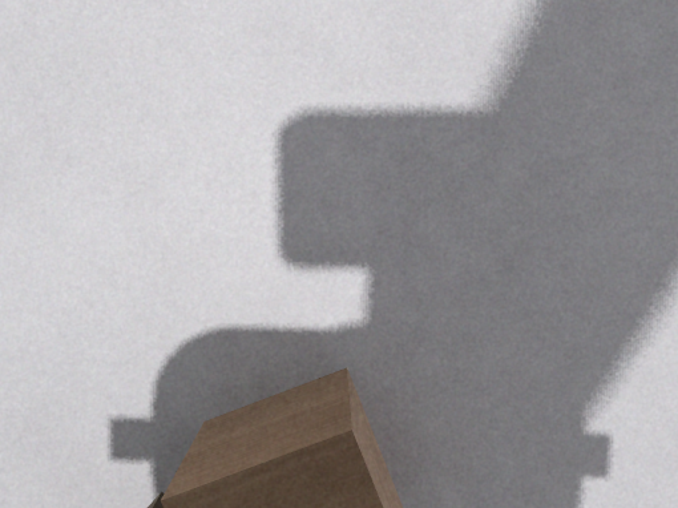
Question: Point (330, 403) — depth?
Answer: 132 millimetres

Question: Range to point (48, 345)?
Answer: 152 millimetres

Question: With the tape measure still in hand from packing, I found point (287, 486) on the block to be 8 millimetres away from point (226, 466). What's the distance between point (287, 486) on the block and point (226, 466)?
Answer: 8 millimetres

